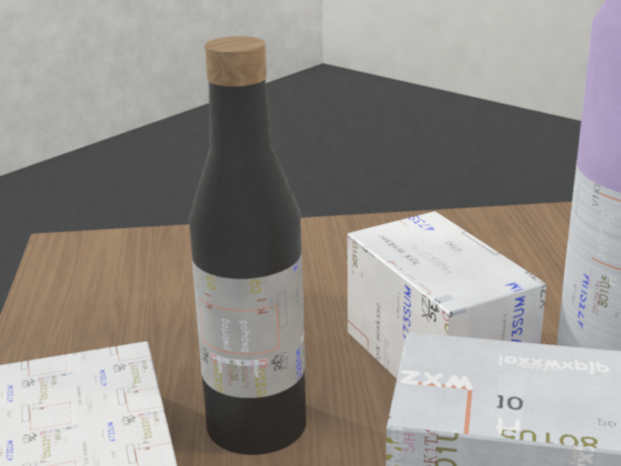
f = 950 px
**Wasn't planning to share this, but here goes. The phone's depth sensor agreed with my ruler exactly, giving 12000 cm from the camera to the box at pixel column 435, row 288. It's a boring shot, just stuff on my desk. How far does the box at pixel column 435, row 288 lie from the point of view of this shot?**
12000 cm can't be right. It looks like about 55.9 cm.

